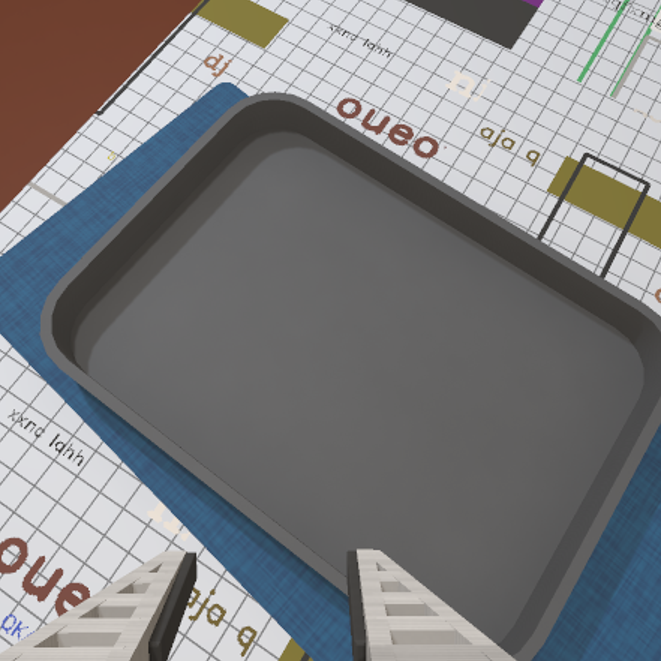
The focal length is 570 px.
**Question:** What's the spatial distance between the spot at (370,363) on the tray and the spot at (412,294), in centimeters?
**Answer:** 4.7 centimeters.

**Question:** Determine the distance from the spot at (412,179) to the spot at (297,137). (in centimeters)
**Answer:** 8.1 centimeters.

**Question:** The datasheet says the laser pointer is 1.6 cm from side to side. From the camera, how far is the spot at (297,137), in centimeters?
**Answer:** 35.1 centimeters.

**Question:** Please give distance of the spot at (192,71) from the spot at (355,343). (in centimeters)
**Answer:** 21.3 centimeters.

